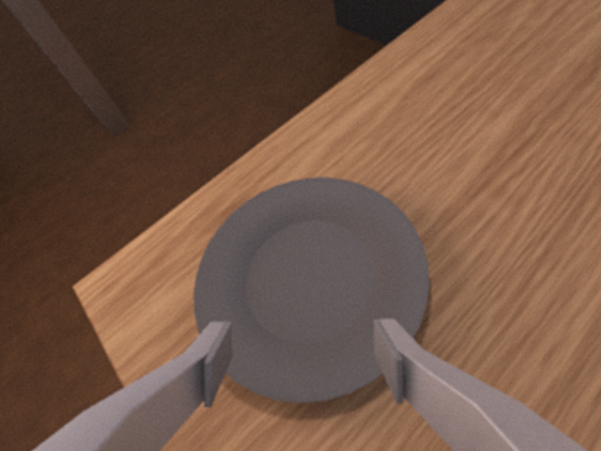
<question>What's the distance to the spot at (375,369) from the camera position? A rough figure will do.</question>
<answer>0.26 m</answer>
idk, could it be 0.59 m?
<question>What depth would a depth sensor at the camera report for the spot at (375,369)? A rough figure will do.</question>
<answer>0.26 m</answer>
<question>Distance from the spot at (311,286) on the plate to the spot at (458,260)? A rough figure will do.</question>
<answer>0.11 m</answer>
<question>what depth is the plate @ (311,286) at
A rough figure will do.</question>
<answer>0.32 m</answer>
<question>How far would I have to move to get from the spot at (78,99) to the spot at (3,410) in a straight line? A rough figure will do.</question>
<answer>1.3 m</answer>
